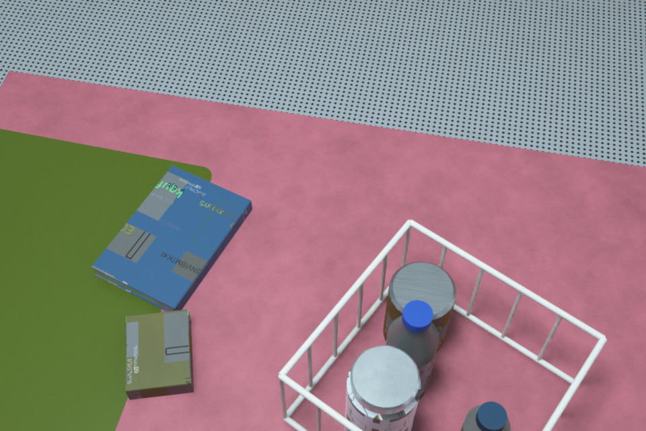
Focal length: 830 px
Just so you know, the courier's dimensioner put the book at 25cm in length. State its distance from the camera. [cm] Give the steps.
Real span = 25.0 cm (as stated)
Edges: (132, 294), (210, 183)
Apparent span = √((210 − 132)² + (294 − 183)²) = 136 px
Depth = focal length × real span / apparent span = 830 × 25.0 / 136 = 152.6 cm
